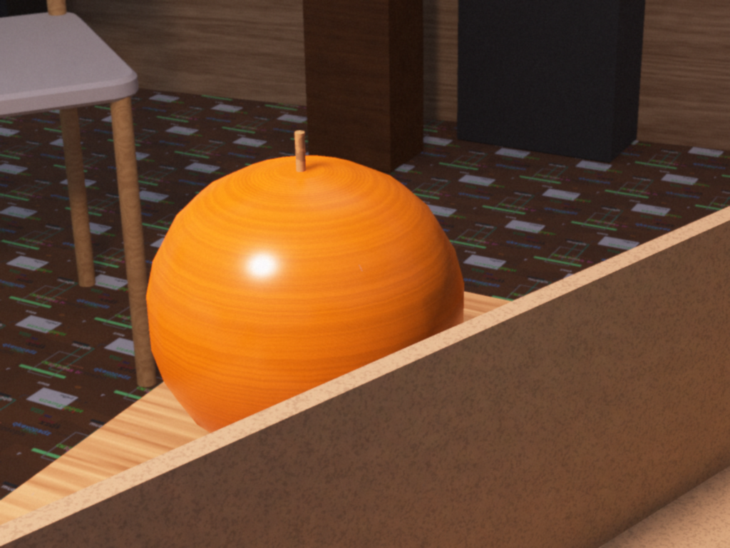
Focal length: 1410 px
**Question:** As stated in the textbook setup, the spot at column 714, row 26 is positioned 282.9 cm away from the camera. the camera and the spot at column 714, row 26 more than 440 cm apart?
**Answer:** nope

